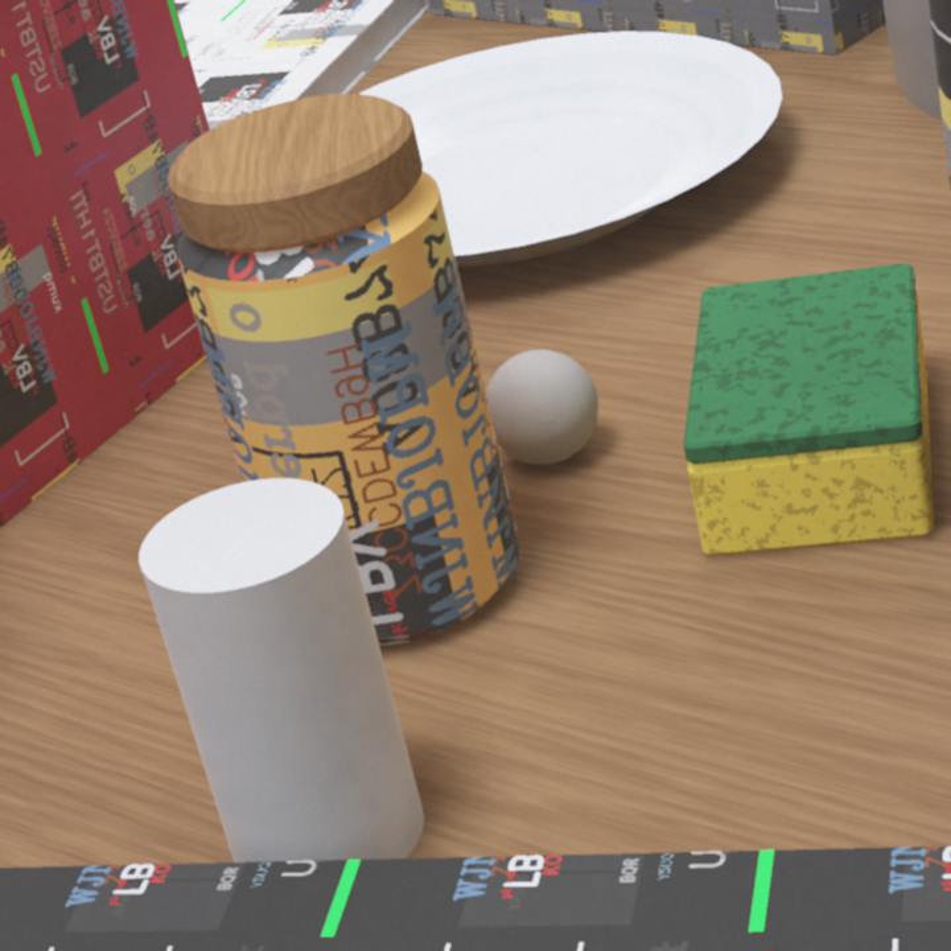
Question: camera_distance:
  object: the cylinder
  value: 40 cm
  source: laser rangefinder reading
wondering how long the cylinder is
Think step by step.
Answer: Distance = 40.0 cm (from the question)
Opposite edges: (228, 486), (327, 859)
Size in pixels = sqrt((327 - 228)^2 + (859 - 486)^2) = 386 px
Focal length ≈ 2380 px
Physical size = distance * size in pixels / focal length = 40.0 * 386 / 2380 = 6.5 cm
